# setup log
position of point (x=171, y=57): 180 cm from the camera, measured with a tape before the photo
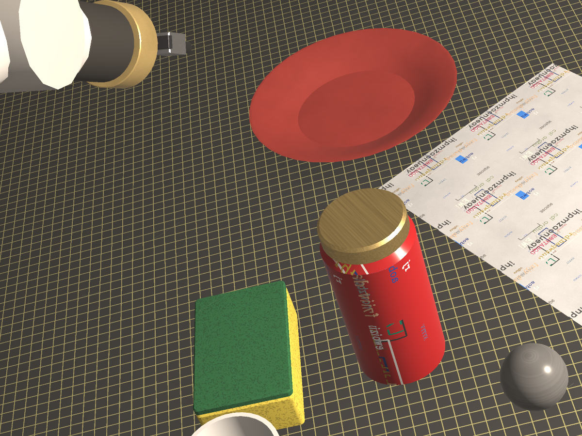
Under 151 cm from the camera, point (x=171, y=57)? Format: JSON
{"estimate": false}
